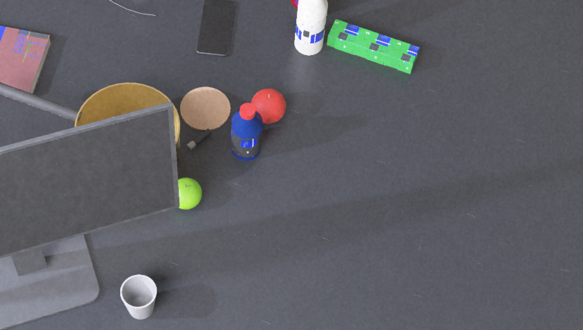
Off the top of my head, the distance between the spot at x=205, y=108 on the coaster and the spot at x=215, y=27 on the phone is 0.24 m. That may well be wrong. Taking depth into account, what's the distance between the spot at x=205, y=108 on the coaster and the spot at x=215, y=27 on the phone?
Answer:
approximately 0.2 m
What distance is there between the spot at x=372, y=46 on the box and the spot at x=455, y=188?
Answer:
approximately 0.35 m
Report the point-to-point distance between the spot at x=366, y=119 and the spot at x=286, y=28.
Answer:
approximately 0.28 m
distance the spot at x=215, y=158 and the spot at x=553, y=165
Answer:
approximately 0.68 m
